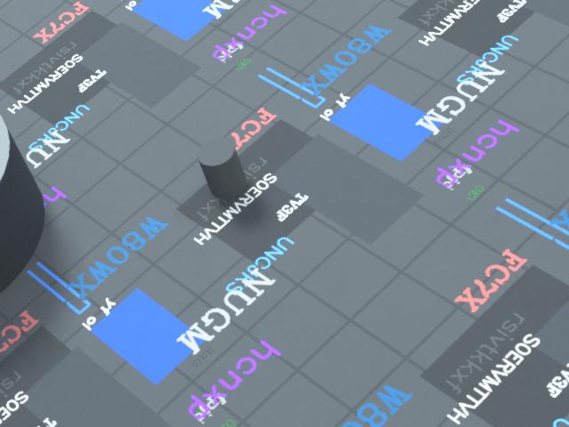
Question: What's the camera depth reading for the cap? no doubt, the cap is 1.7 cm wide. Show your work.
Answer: Physical span = 1.7 cm (given)
Opposite edges: (204, 175), (239, 161)
Span in the image = √((239 - 204)² + (175 - 161)²) = 38 px
Focal length ≈ 1390 px
Depth = focal length × physical span / span in the image = 1390 × 1.7 / 38 = 62.2 cm
